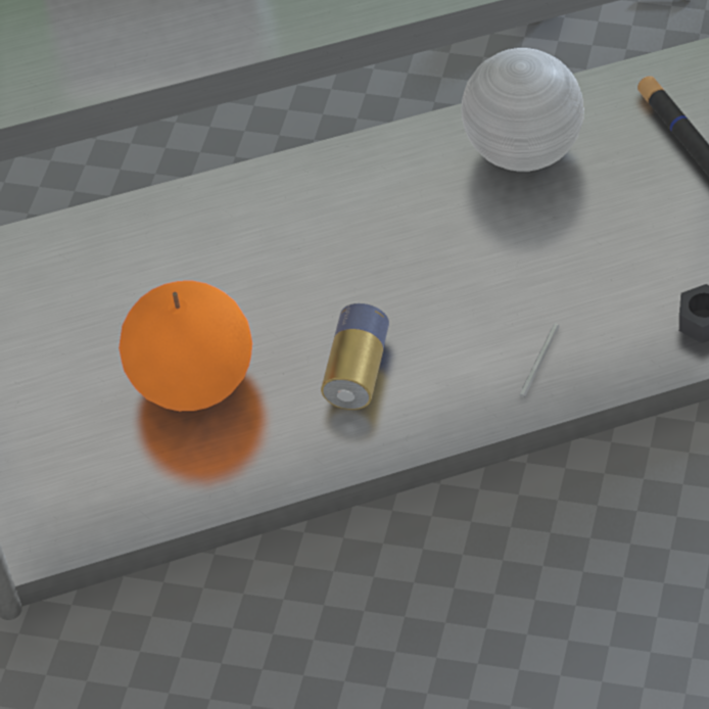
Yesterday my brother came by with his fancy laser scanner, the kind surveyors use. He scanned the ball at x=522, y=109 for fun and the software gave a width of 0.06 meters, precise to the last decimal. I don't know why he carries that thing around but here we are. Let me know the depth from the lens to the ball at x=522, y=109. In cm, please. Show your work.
Real span = 6.0 cm, as given
Edges: (462, 109), (582, 109)
Span in the image = 582 − 462 = 120 px
Focal length ≈ 2560 px
Distance = focal length × real span ÷ span in the image = 2560 × 6.0 ÷ 120 = 128.0 cm
